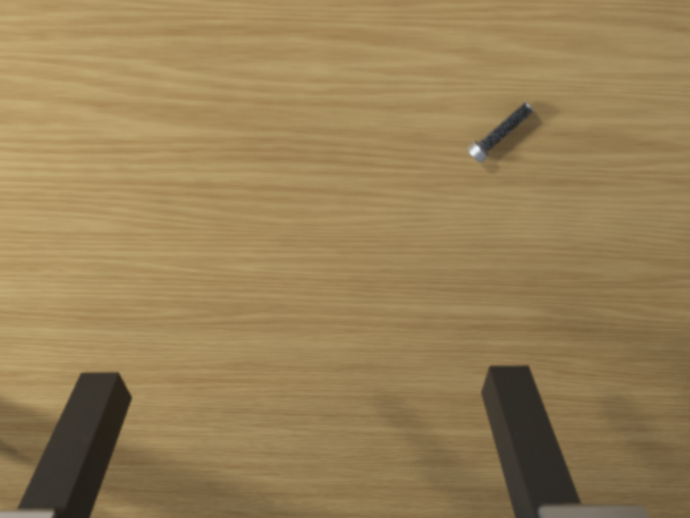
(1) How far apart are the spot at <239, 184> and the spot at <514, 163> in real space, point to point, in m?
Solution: 0.103 m.
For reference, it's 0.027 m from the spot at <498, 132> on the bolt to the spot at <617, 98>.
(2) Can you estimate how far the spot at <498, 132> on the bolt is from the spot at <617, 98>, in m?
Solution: 0.027 m.
